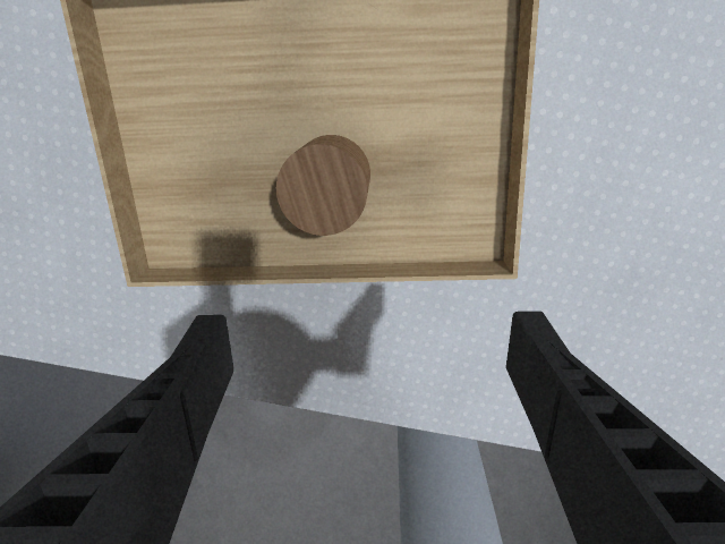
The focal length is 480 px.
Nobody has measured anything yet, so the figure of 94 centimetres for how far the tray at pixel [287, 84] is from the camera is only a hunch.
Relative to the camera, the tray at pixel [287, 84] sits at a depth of 26.9 centimetres.
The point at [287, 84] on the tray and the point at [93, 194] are 14.2 centimetres apart.
